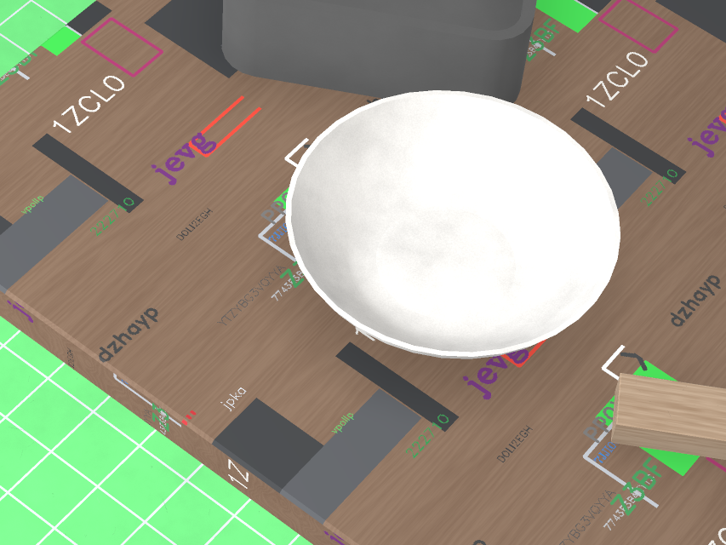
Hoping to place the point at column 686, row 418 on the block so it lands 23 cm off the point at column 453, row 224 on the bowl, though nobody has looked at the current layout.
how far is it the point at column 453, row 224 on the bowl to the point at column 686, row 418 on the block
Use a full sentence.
Taking depth into account, the point at column 453, row 224 on the bowl and the point at column 686, row 418 on the block are 18 cm apart.

